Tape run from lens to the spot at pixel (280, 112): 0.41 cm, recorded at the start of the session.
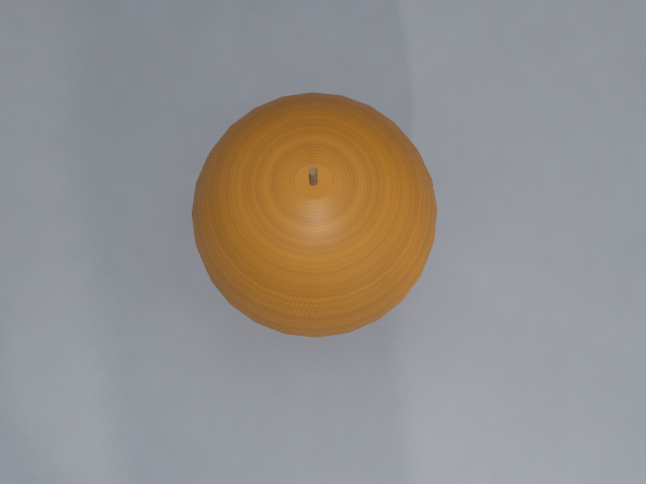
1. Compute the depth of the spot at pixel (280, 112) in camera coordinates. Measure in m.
0.41 cm can't be right. It looks like about 0.411 m.
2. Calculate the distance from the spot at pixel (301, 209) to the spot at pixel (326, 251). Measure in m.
0.014 m
